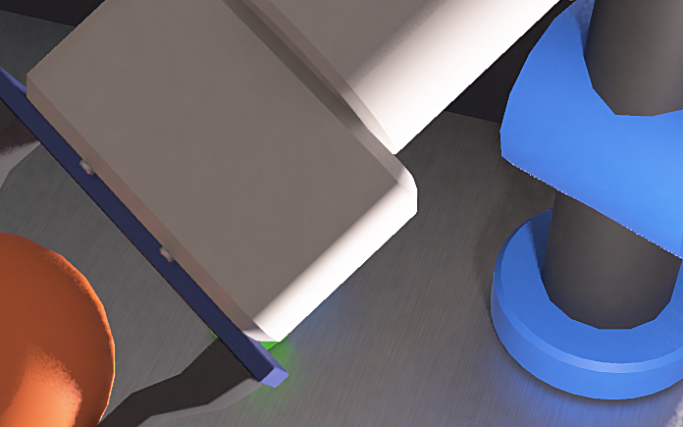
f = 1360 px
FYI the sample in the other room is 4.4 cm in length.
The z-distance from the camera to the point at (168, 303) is 87.7 cm.
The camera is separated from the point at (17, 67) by 103.3 cm.
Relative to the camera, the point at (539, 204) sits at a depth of 93.7 cm.
